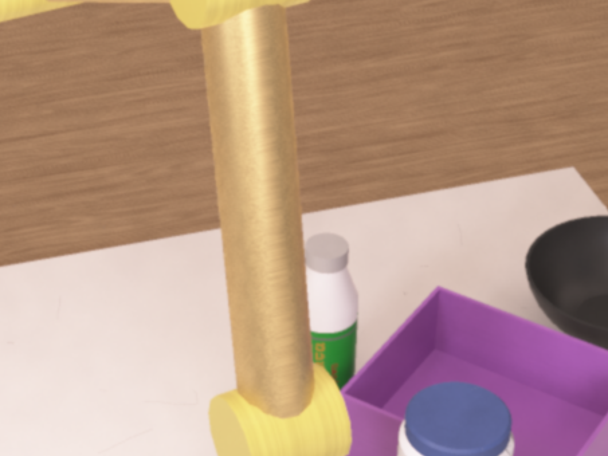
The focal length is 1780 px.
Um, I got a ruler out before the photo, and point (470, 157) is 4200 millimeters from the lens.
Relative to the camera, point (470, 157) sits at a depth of 4200 millimeters.
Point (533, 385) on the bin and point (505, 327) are 68 millimeters apart.
